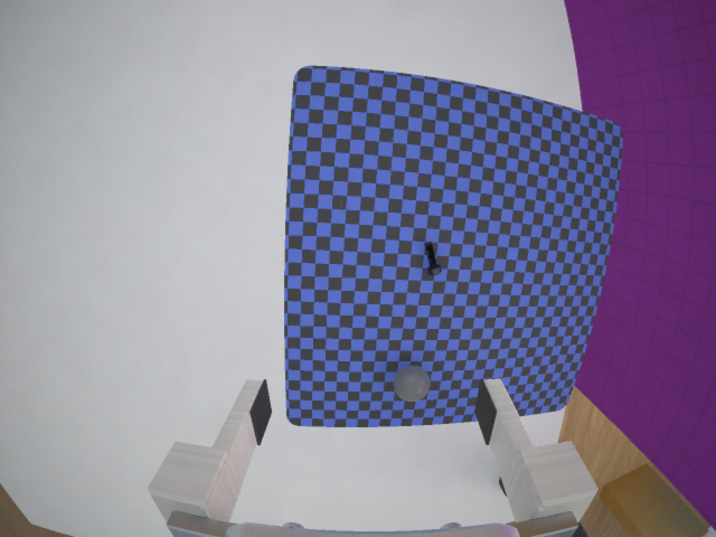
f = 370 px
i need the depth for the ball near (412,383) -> 364 mm
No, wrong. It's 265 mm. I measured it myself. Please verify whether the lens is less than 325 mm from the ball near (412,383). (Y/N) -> Y
